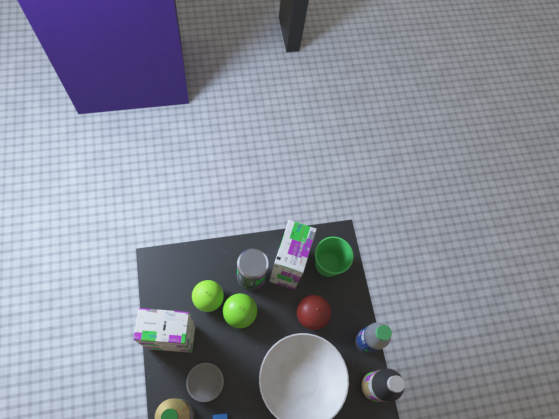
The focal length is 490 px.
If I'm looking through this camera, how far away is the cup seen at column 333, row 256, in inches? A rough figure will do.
About 46 in.
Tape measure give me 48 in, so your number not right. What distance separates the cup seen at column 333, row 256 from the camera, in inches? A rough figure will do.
I'll go with the given 48 in.
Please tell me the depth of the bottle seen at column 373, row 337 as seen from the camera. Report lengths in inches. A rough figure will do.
That's 41 in.
